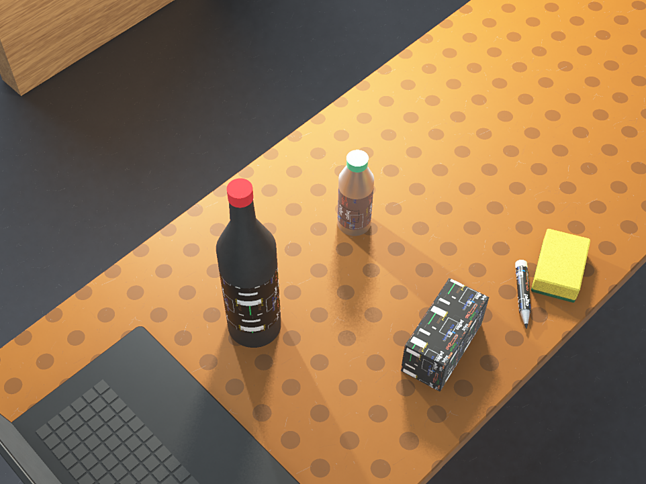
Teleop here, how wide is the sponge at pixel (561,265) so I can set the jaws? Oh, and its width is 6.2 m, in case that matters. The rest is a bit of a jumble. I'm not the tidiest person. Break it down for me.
6.2 m can't be right, so I'll go by the picture.
Distance ≈ 128.0 cm
Endpoints: (539, 260), (583, 271)
Size in pixels = sqrt((583 - 539)^2 + (271 - 260)^2) = 45 px
Focal length ≈ 910 px
Physical size = distance * size in pixels / focal length = 128.0 * 45 / 910 = 6.3 cm
